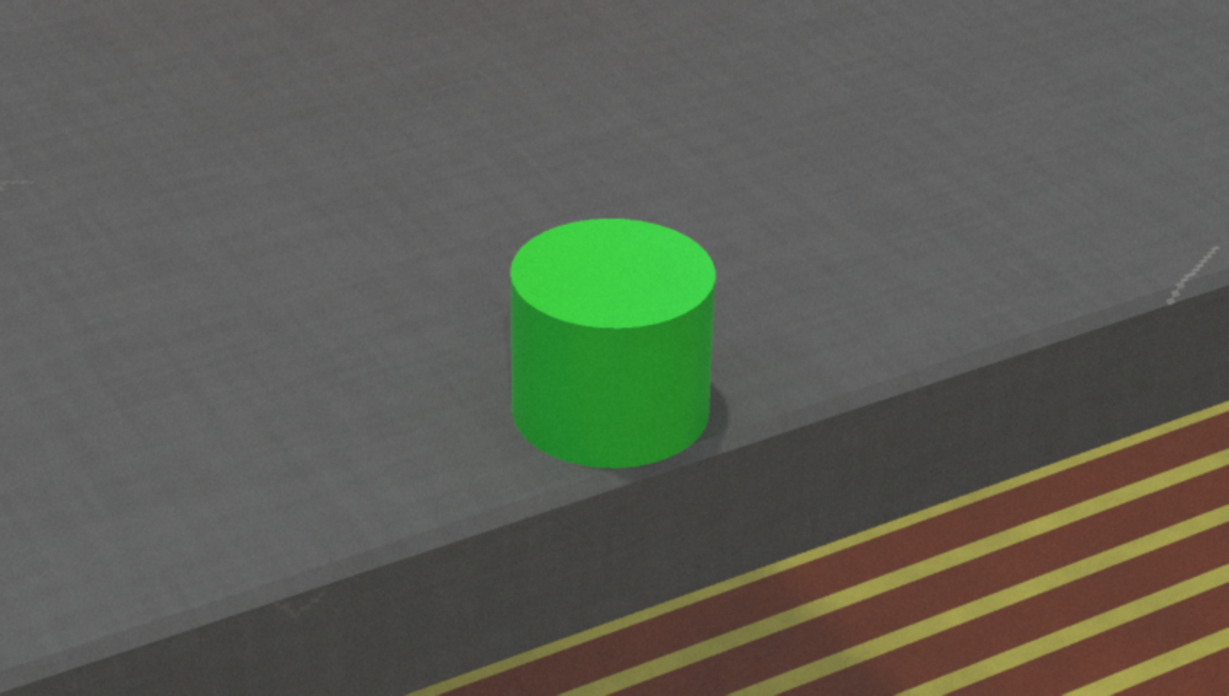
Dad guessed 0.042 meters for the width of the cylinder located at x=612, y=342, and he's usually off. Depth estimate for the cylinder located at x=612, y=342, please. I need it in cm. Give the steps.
Real size ~ 3.0 cm
Edge pixels: (512, 343), (710, 343)
Apparent size = 710 - 512 = 198 px
Focal length ~ 2490 px
Depth = focal length * real size / apparent size = 2490 * 3.0 / 198 = 37.7 cm
